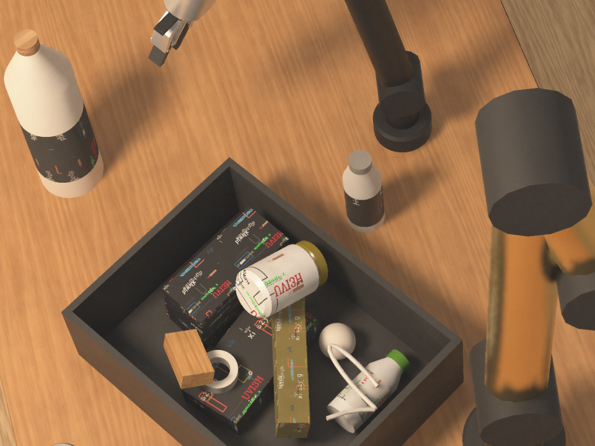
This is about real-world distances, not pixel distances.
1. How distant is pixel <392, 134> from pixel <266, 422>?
approximately 0.44 meters
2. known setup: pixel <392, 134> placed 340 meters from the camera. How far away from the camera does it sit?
340 meters can't be right. It looks like about 2.59 meters.
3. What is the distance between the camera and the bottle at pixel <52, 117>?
approximately 2.46 meters
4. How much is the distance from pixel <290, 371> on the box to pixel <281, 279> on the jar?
approximately 0.12 meters
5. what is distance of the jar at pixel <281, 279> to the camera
approximately 2.36 meters
